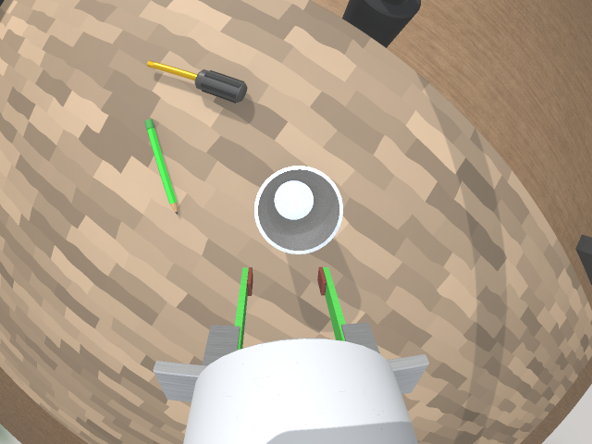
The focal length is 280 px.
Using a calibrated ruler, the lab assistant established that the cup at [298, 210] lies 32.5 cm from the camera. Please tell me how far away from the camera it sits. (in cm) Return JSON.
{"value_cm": 32.5}
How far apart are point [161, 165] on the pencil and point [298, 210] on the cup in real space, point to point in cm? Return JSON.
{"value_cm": 17.1}
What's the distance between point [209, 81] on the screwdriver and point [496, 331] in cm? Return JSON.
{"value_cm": 56.8}
